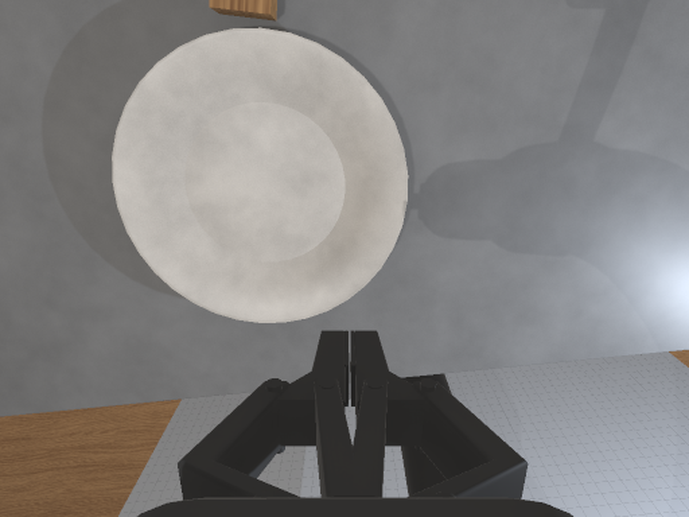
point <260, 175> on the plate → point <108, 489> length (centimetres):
165.2
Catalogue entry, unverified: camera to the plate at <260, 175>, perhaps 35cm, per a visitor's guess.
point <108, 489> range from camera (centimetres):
155.3
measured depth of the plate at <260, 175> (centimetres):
35.4
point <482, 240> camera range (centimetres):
37.5
